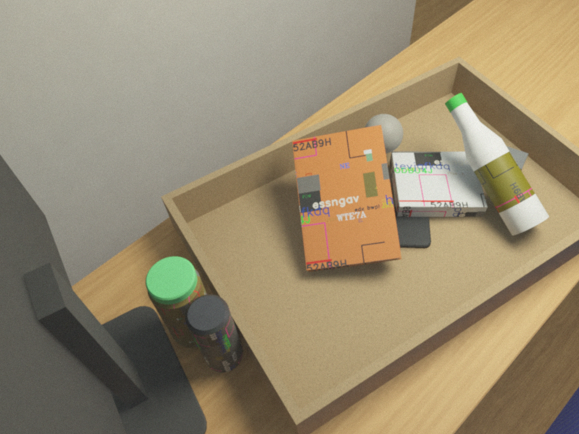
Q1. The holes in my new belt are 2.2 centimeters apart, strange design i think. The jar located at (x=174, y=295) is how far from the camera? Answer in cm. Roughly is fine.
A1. Maybe 63 centimeters.

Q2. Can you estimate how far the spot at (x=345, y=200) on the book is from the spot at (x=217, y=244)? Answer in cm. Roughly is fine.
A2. Roughly 22 centimeters in a straight line.

